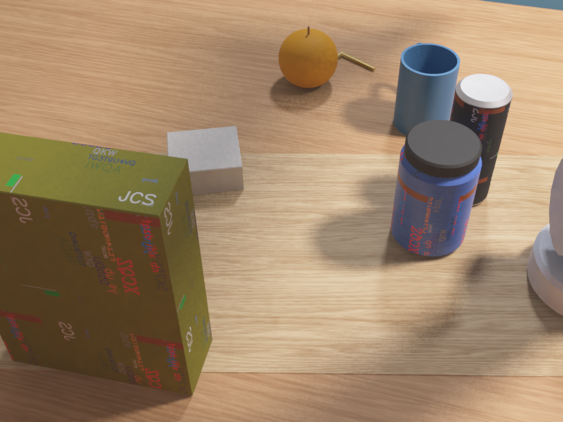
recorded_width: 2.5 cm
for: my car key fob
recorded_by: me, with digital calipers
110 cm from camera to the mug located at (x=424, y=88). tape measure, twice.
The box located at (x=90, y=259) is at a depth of 69.8 cm.
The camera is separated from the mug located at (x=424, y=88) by 110 cm.
